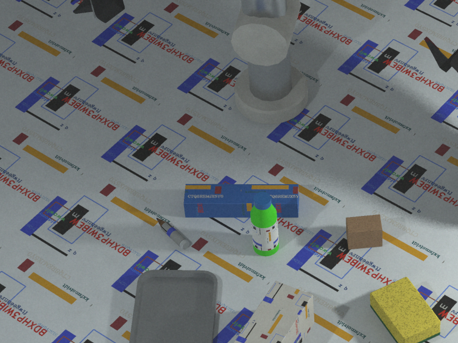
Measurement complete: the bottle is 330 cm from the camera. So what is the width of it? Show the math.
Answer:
Depth = 330.0 cm (from the question)
Edge pixels: (251, 225), (277, 223)
Span in pixels = √((277 − 251)² + (225 − 223)²) = 26 px
Focal length ≈ 1900 px
Physical span = depth × span in pixels ÷ focal length = 330.0 × 26 ÷ 1900 = 4.5 cm
